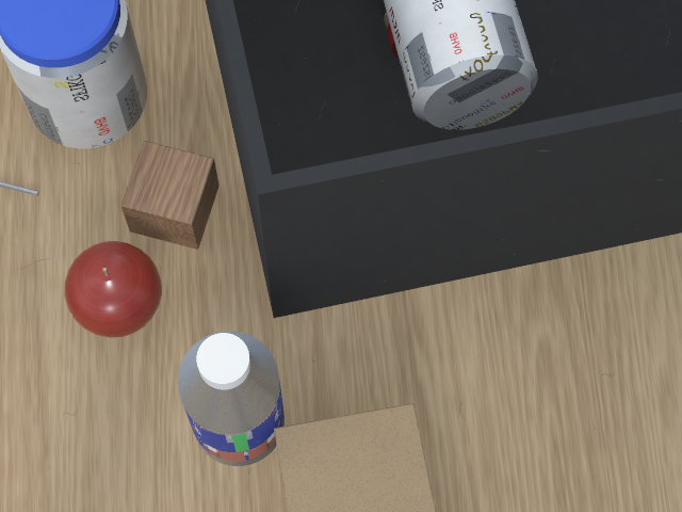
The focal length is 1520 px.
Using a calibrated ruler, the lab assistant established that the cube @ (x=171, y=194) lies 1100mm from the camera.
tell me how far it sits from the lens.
1100mm
